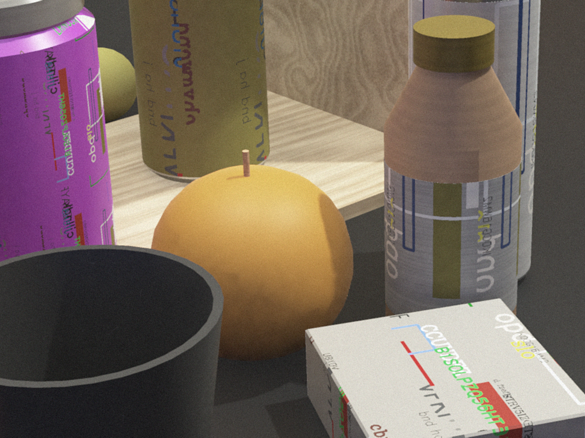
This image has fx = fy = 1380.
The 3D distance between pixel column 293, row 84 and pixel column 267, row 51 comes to 2.7 cm.
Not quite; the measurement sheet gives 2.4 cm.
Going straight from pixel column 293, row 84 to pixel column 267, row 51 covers 2.4 cm.
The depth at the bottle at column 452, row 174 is 44.4 cm.
